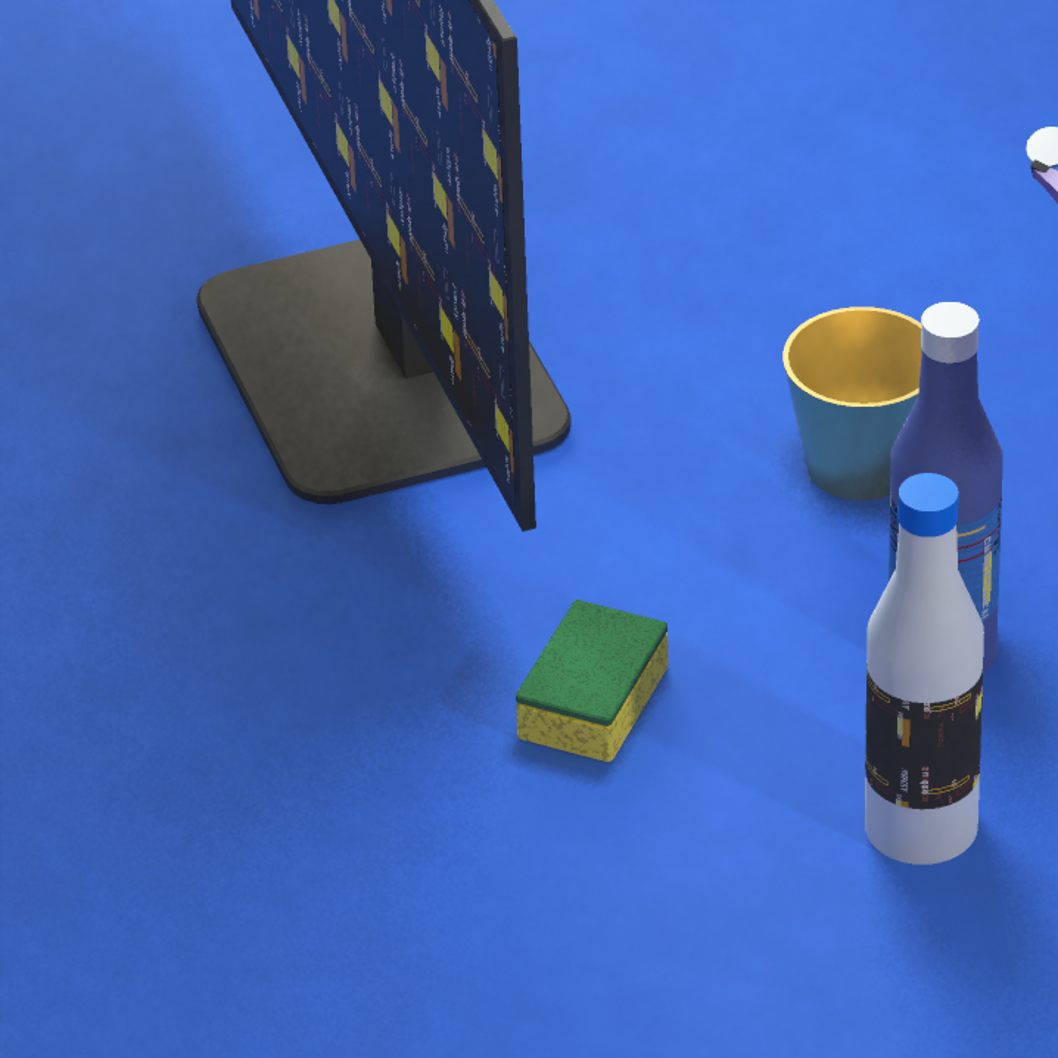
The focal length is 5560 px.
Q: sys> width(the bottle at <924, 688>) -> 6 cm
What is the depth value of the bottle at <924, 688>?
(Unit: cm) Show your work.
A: Physical size = 6.0 cm (given)
Opposite edges: (866, 668), (981, 669)
Size in pixels = sqrt((981 - 866)^2 + (669 - 668)^2) = 115 px
Depth = focal length * physical size / size in pixels = 5560 * 6.0 / 115 = 290.1 cm
